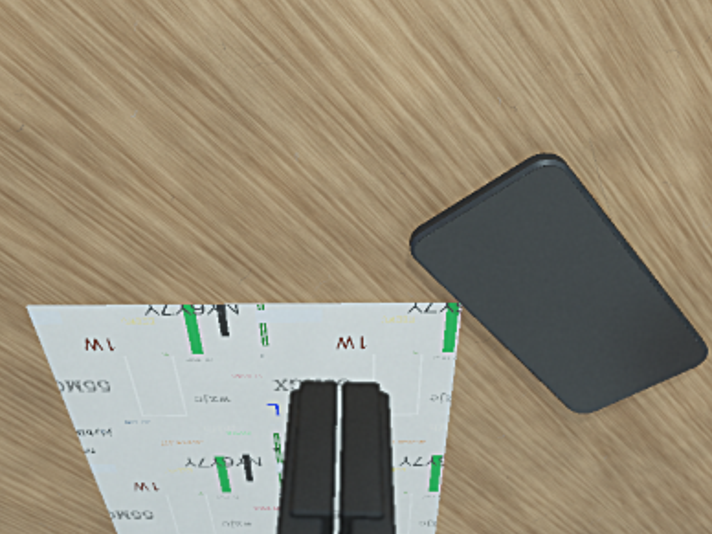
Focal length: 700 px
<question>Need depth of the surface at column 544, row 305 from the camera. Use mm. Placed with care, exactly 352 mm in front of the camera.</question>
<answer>352</answer>
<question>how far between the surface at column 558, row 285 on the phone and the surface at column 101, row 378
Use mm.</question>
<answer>255</answer>
